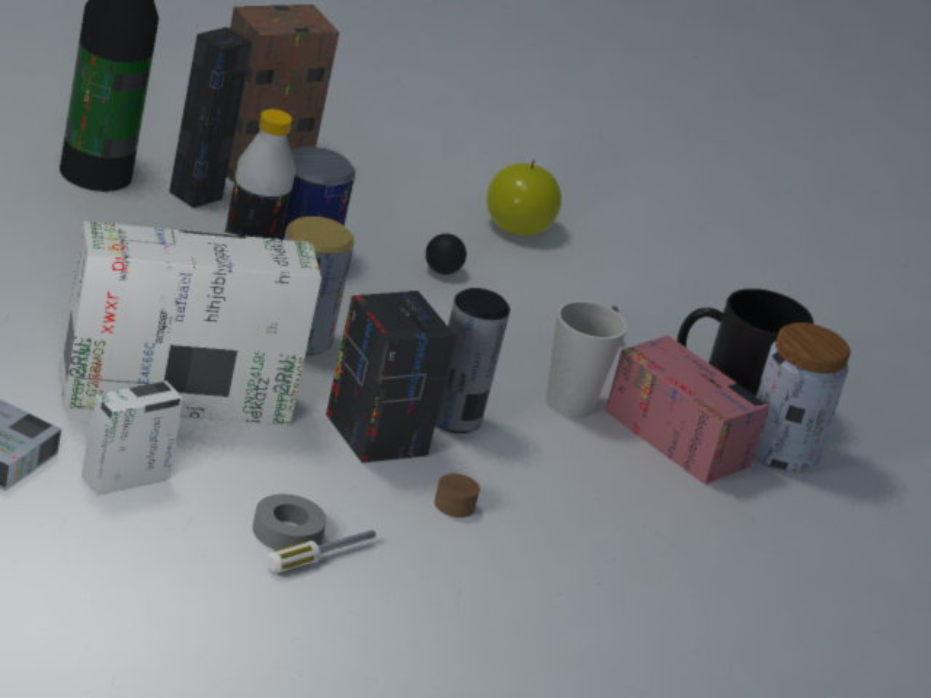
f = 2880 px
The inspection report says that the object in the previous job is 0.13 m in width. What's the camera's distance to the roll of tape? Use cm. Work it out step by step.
Real size ≈ 6.3 cm
Opposite edges: (253, 522), (325, 522)
Apparent size = 325 − 253 = 72 px
Distance from the camera = focal length × real size / apparent size = 2880 × 6.3 / 72 = 252.0 cm
